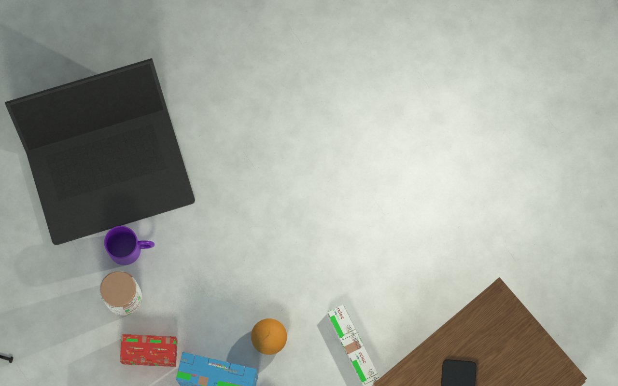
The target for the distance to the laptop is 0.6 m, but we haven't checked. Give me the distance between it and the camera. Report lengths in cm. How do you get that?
Physical size: about 34.8 cm
Edges: (32, 173), (173, 130)
Size in the image = sqrt((173 - 32)^2 + (173 - 130)^2) = 147 px
Focal length: about 1970 px
Depth = focal length * physical size / size in the image = 1970 * 34.8 / 147 = 466.4 cm
